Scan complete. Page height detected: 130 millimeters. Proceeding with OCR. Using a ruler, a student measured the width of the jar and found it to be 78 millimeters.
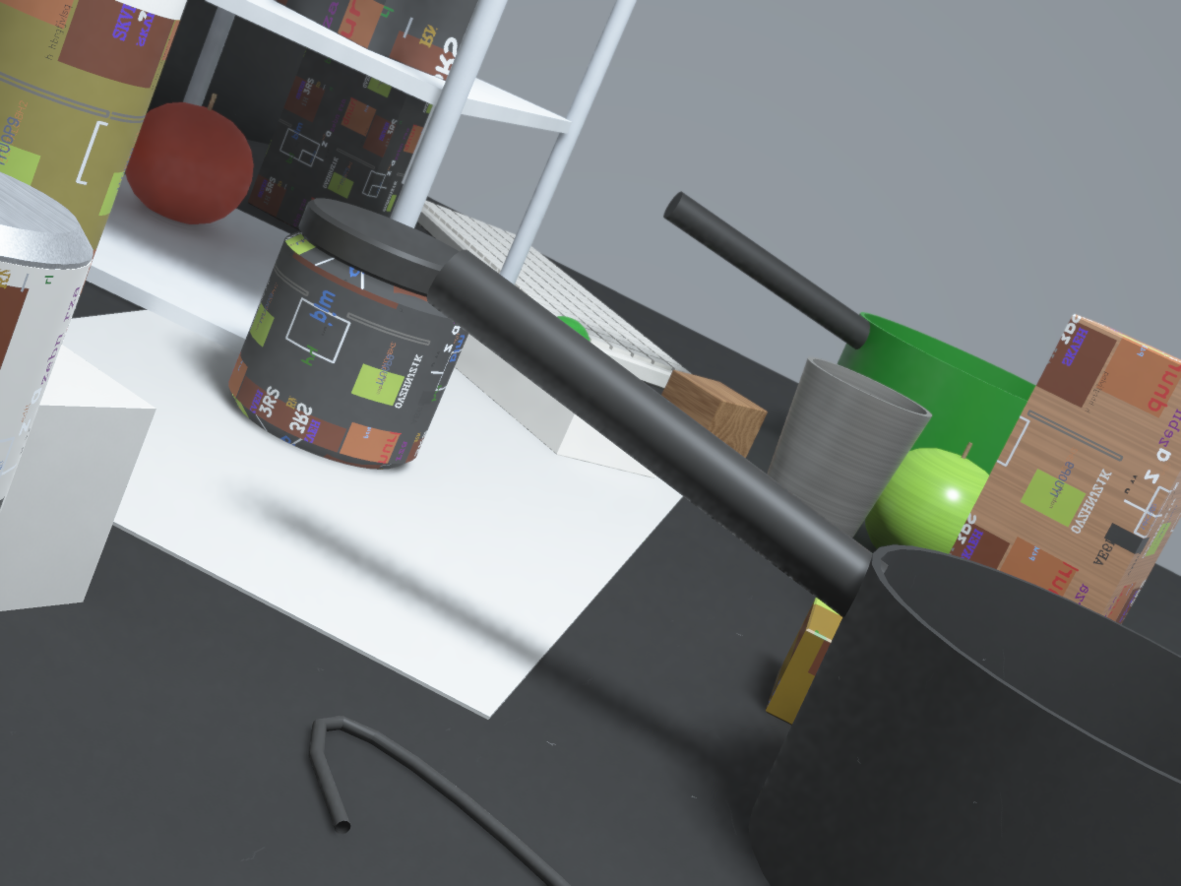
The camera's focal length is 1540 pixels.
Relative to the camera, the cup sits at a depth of 739 millimeters.
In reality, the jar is 78 millimeters wide.
